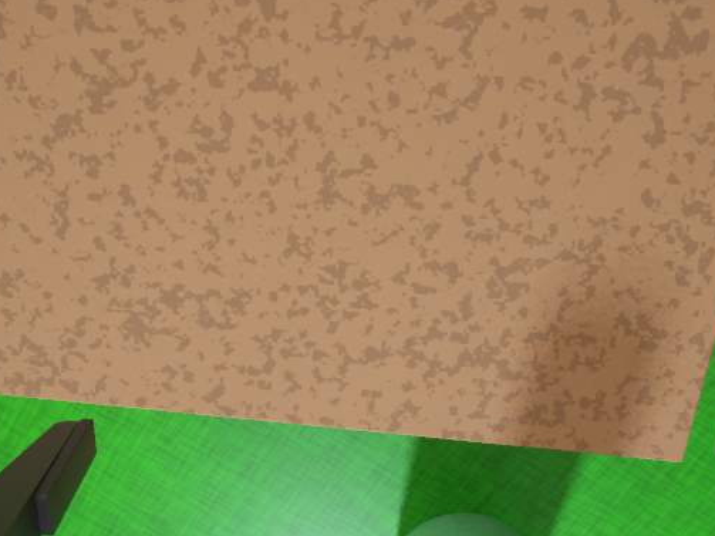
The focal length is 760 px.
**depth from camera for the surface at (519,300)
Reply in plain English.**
Approximately 216 mm.

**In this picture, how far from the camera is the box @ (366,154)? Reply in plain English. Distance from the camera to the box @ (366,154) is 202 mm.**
No need to estimate: it's 202 mm.

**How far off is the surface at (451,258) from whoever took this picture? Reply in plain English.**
The depth is 212 mm.

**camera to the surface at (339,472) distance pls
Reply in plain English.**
That's 309 mm.

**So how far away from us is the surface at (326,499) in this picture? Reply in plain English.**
The depth is 314 mm.

